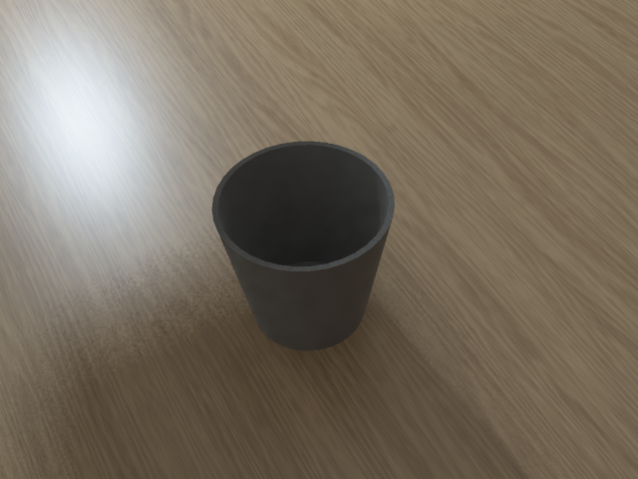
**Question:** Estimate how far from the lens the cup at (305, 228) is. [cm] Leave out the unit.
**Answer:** 50

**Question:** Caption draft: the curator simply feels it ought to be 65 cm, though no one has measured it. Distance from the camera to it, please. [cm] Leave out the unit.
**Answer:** 50

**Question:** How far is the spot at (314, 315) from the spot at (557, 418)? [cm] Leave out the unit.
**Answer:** 13

